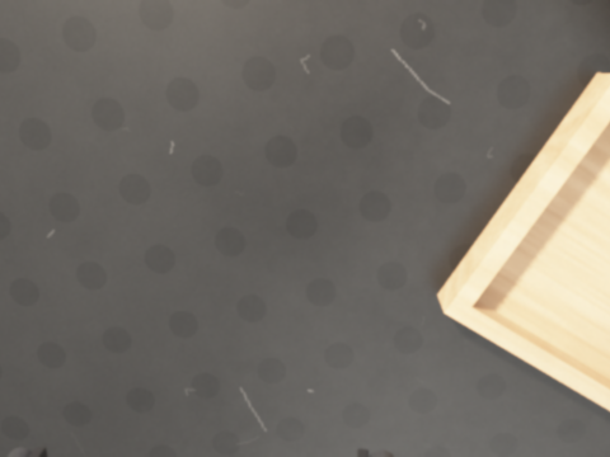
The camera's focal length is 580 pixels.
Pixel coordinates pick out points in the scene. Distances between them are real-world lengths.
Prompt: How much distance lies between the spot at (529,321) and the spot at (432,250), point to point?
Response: roughly 5.1 centimeters

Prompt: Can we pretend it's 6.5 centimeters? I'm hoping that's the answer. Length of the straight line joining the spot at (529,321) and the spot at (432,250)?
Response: Close to 5.1 centimeters.

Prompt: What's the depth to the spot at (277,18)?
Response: Depth: 21.7 centimeters.

